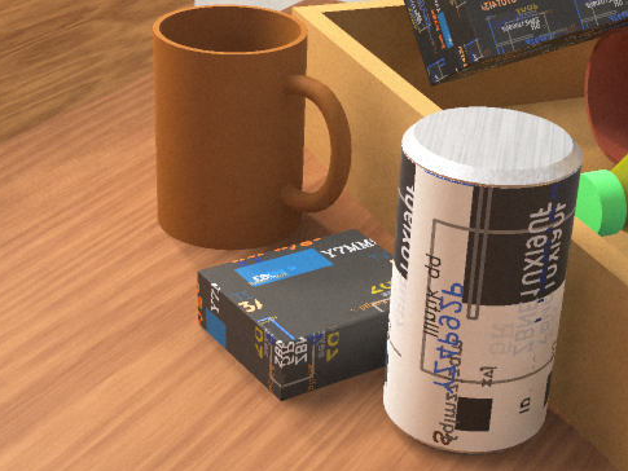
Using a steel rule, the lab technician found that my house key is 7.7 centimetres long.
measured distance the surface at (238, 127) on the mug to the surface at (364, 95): 8.6 centimetres
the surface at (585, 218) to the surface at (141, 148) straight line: 27.9 centimetres
